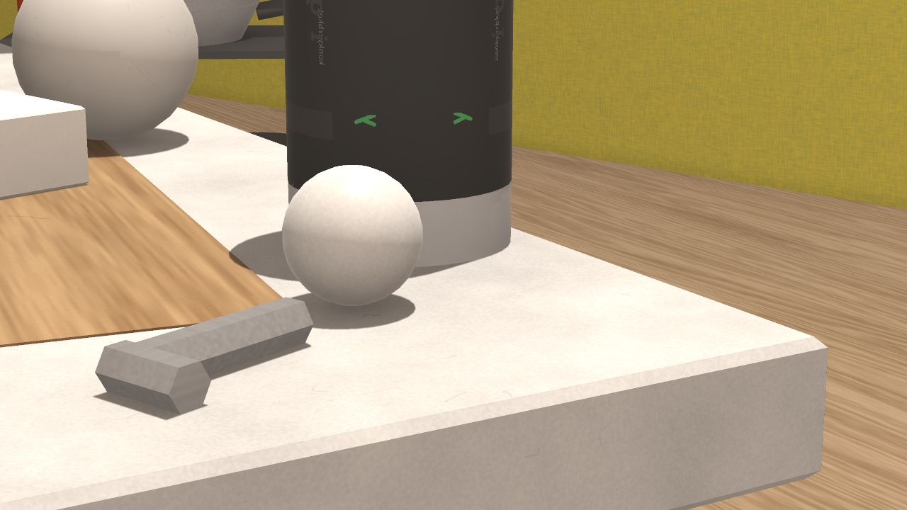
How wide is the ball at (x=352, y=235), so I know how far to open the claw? 28 mm
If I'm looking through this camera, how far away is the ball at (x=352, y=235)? 331 mm
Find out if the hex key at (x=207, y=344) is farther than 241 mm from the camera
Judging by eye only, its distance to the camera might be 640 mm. yep
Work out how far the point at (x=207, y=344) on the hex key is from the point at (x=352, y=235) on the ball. 43 mm
